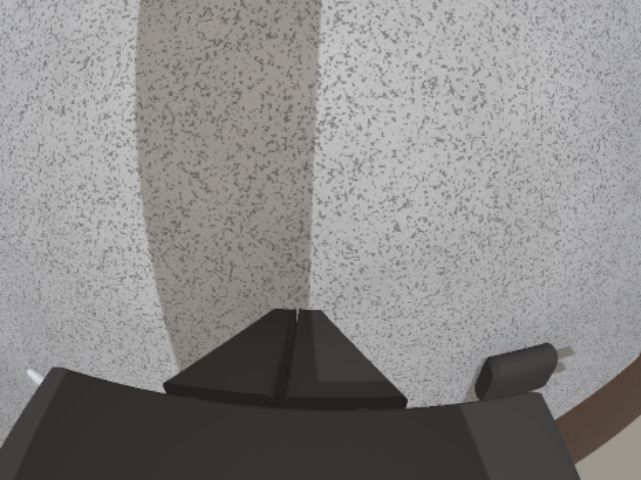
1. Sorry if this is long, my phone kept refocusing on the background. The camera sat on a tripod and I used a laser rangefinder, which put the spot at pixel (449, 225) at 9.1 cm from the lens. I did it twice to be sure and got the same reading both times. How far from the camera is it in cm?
9.1 cm
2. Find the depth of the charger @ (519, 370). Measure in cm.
about 10.8 cm
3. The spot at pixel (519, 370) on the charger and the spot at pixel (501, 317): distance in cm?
about 2.6 cm
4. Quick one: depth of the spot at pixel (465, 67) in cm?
about 7.1 cm
